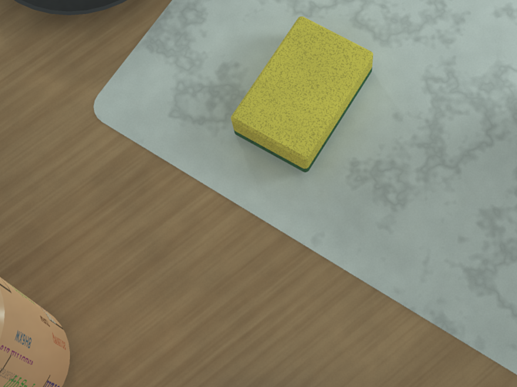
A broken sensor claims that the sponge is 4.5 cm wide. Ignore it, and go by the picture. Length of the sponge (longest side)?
9.5 cm
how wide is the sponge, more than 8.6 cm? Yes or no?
no
